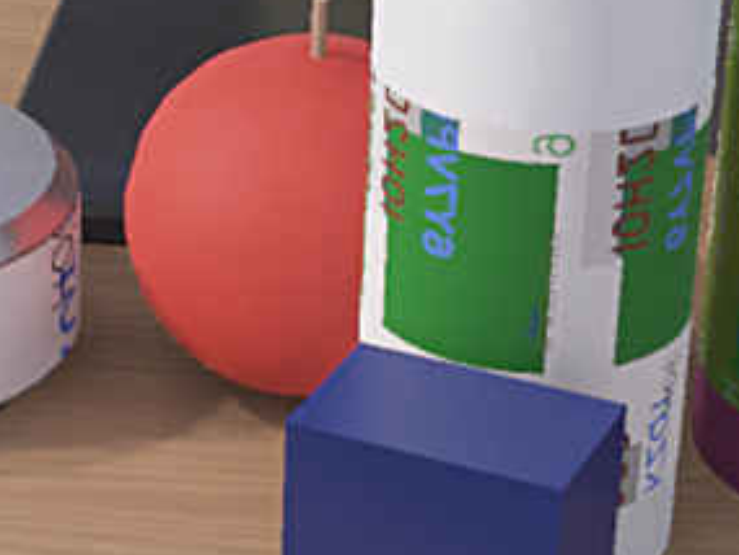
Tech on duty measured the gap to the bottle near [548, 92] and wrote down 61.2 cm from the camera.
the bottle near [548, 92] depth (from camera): 61.2 cm.
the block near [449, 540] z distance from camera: 60.8 cm.
